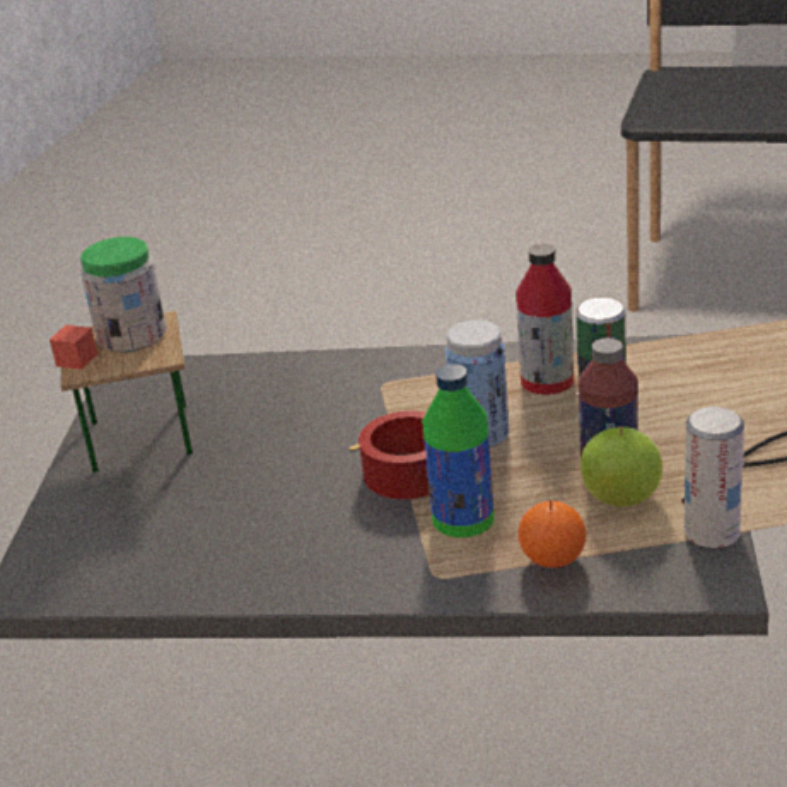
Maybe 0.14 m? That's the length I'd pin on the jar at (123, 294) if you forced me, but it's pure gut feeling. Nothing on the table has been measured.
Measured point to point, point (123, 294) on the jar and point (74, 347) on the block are 0.08 m apart.
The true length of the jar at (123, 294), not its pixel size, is 0.13 m.
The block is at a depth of 1.53 m.
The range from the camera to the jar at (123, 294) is 1.52 m.
